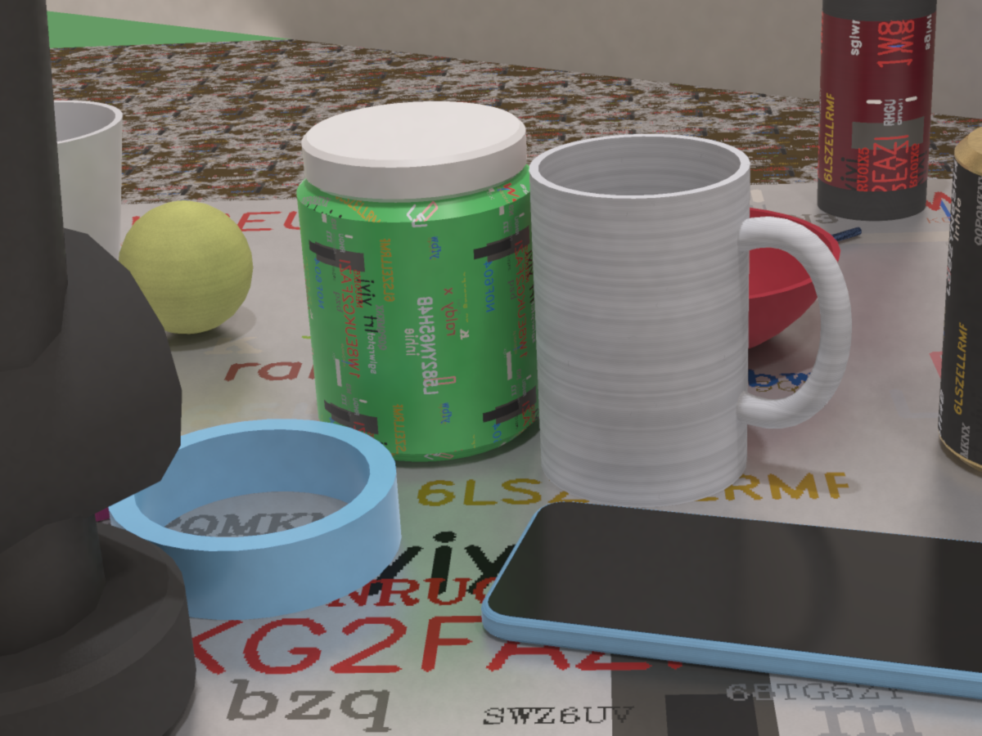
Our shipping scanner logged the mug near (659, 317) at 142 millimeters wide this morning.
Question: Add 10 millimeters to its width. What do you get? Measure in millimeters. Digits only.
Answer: 152

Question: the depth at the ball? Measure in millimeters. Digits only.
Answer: 972

